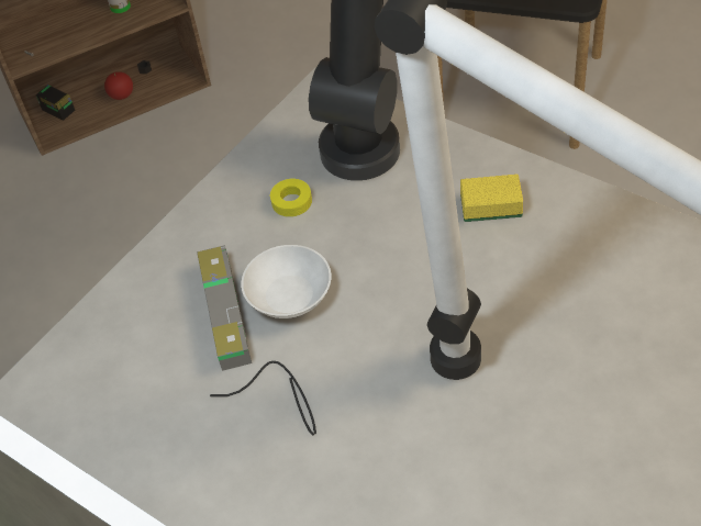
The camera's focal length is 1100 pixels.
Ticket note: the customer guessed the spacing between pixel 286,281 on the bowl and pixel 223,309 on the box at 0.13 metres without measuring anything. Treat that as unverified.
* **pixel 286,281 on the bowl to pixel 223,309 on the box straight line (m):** 0.11
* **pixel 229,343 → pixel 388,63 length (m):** 1.96
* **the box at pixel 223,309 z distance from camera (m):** 1.55
